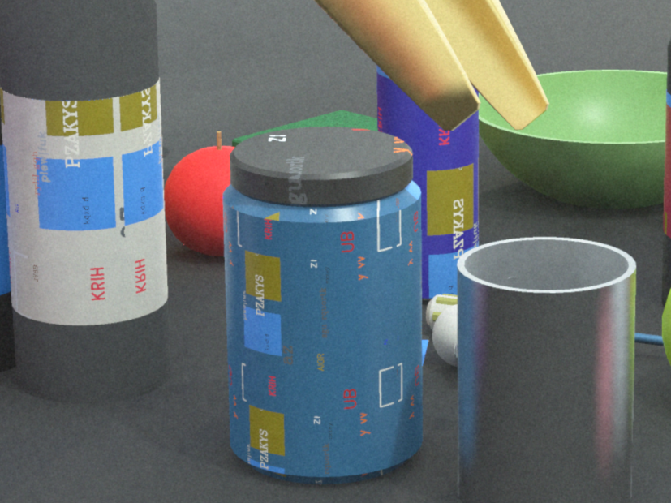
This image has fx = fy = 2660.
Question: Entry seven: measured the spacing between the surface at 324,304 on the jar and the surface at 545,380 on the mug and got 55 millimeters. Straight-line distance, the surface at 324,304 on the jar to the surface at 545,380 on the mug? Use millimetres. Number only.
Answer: 55

